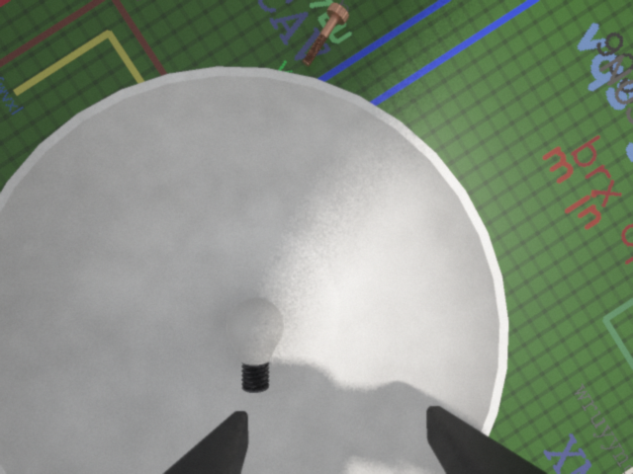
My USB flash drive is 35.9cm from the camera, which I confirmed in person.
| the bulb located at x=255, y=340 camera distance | 17.2cm |
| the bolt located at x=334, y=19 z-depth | 18.8cm |
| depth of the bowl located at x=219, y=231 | 19.3cm |
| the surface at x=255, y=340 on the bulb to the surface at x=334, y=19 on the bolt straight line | 14.1cm |
